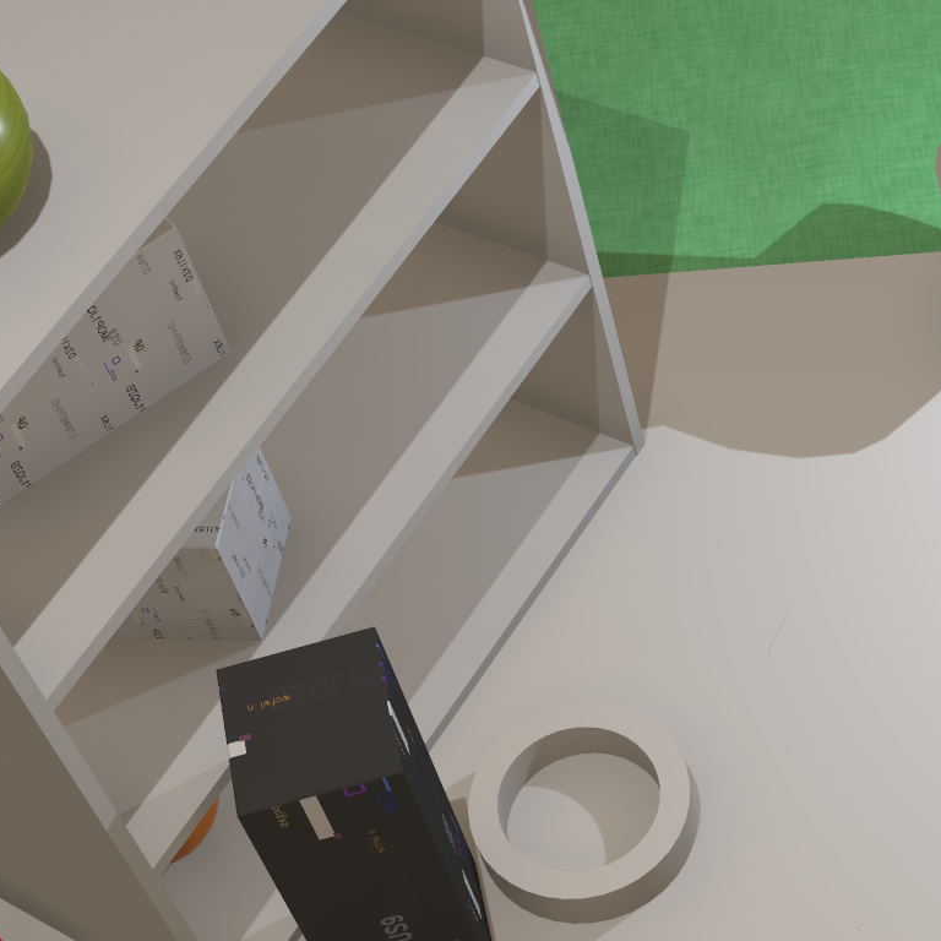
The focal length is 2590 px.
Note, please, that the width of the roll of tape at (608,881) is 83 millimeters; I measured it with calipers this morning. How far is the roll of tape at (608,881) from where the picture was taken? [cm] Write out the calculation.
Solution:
Real span ≈ 8.3 cm (given)
Edge pixels: (478, 847), (688, 777)
Span in pixels = √((688 − 478)² + (847 − 777)²) = 221 px
Distance = focal length × real span / span in pixels = 2590 × 8.3 / 221 = 97.3 cm
